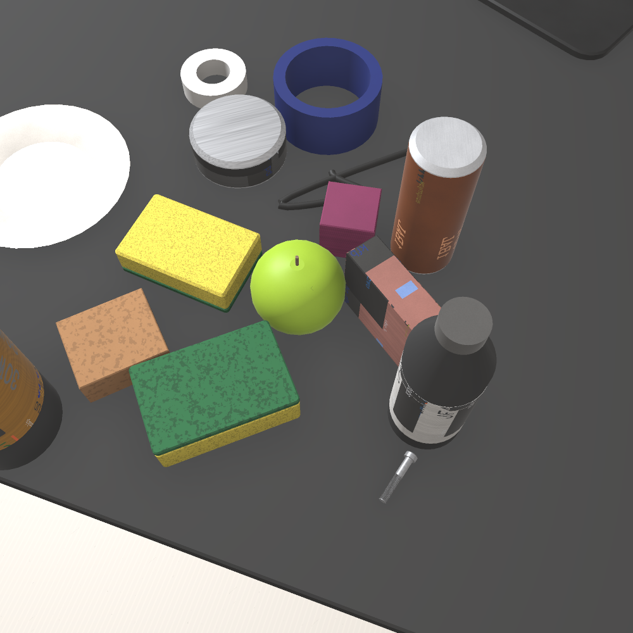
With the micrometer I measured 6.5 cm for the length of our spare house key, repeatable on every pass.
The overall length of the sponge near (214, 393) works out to 10.7 cm.
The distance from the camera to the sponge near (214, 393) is 48.2 cm.
